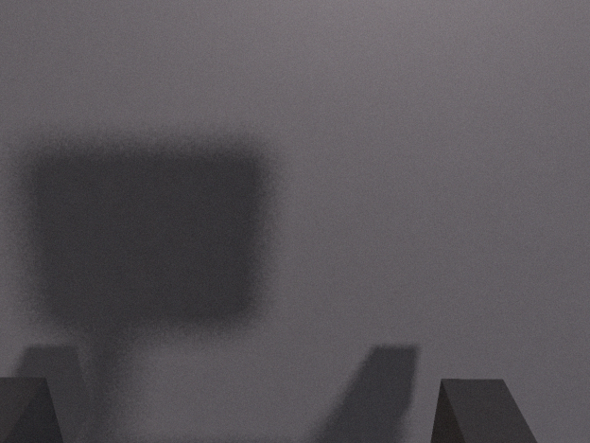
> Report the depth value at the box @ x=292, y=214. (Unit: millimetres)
116 mm
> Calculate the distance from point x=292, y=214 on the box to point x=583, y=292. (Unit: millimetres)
79 mm
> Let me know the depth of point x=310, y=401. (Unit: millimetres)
141 mm
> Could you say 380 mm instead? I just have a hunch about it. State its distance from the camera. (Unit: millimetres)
141 mm
